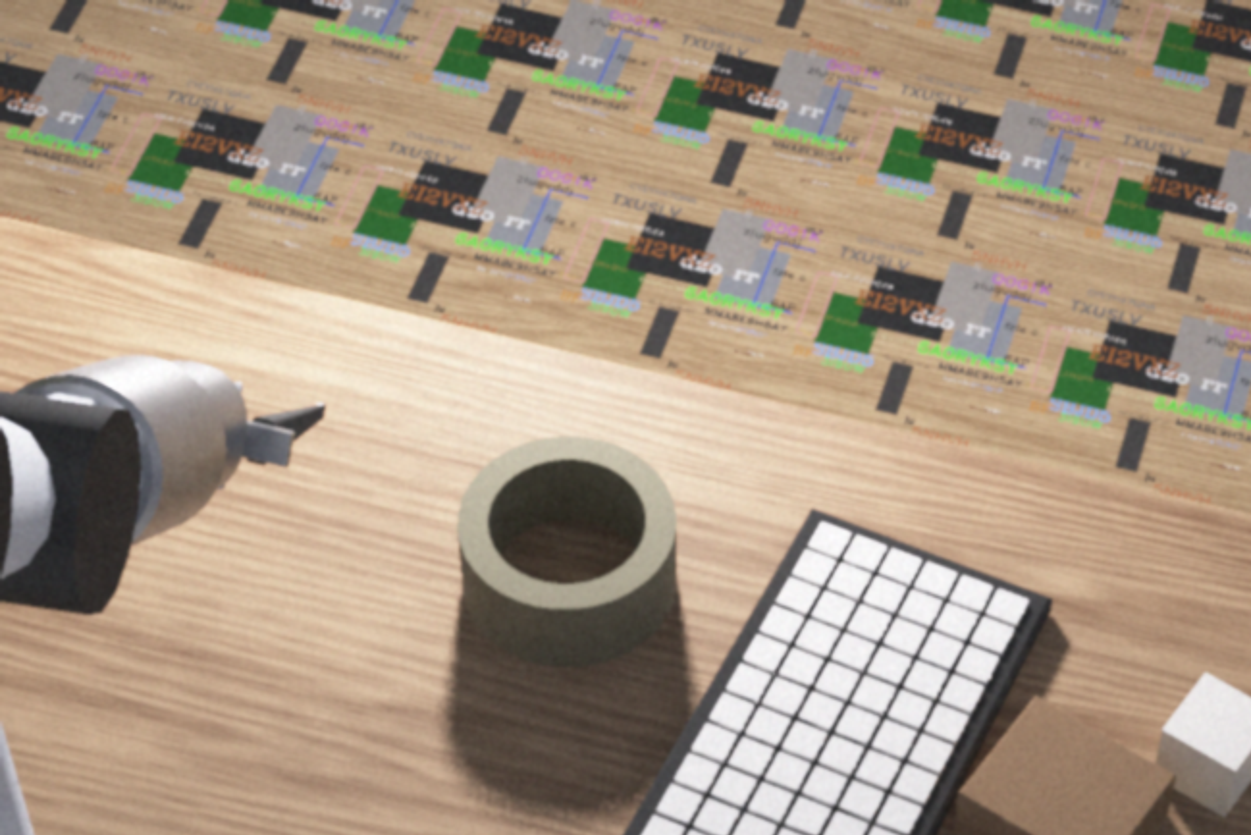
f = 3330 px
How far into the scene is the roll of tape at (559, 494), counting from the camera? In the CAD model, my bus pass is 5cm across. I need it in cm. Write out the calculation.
True size ≈ 10.3 cm
Opposite edges: (459, 551), (675, 551)
Size in pixels = 675 - 459 = 216 px
Distance from the camera = focal length × true size / size in pixels = 3330 × 10.3 / 216 = 158.8 cm
